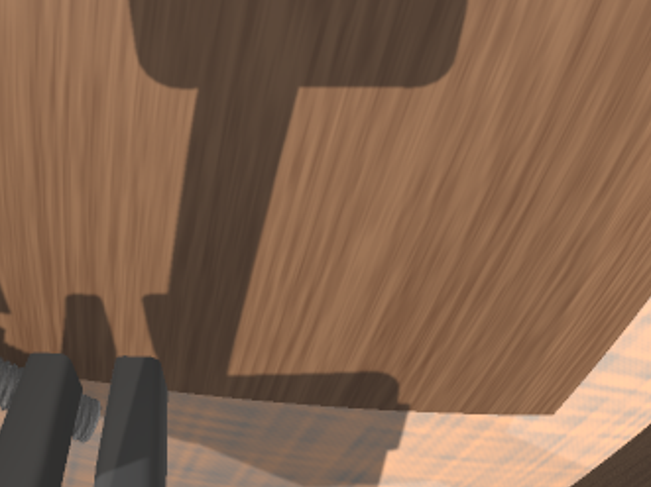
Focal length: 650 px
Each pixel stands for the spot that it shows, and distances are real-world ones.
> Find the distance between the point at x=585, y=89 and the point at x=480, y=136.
Around 0.8 inches.
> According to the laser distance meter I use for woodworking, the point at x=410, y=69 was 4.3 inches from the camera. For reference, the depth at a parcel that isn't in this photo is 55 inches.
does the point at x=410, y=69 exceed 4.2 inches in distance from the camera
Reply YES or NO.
YES.
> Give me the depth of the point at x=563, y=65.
Around 4.3 inches.
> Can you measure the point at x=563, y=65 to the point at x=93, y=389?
Around 5.6 inches.
